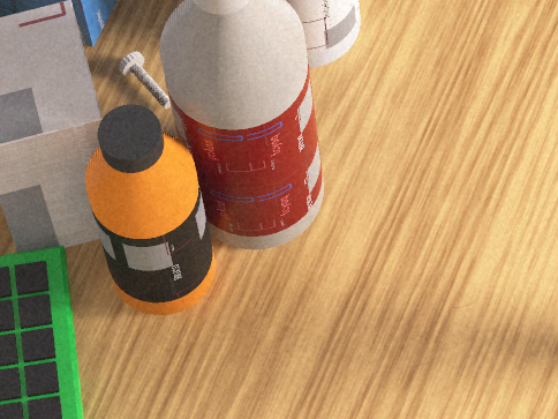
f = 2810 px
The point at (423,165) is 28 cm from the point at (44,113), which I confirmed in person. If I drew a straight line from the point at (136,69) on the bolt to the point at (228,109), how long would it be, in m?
approx. 0.24 m
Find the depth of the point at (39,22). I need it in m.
approx. 1.79 m
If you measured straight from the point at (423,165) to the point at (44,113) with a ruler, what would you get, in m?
0.28 m
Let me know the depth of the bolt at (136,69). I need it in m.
approx. 1.93 m
